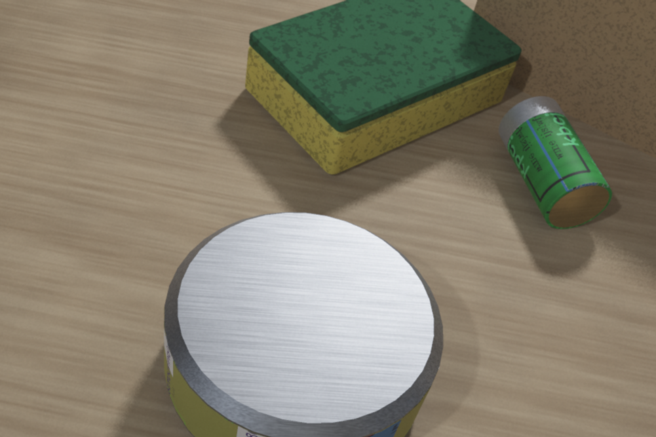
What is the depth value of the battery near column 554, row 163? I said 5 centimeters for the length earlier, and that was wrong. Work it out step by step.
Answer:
Actual size ≈ 5.5 cm
Endpoints: (516, 104), (588, 221)
Size in the image = sqrt((588 - 516)^2 + (221 - 104)^2) = 137 px
Focal length ≈ 810 px
Depth = focal length * actual size / size in the image = 810 * 5.5 / 137 = 32.5 cm
